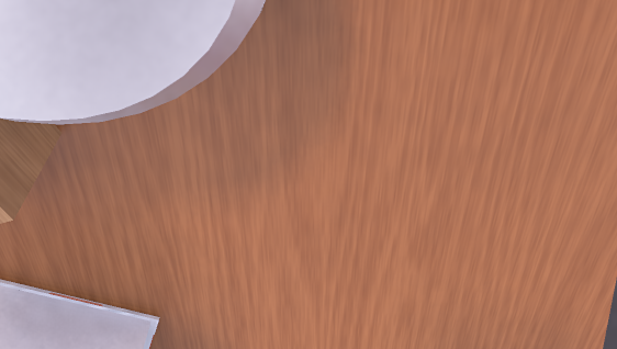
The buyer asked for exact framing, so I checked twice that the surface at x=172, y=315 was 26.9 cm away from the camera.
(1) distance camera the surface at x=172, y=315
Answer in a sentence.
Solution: The answer is 26.9 cm.
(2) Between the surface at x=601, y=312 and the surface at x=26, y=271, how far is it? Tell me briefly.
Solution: 20.8 cm
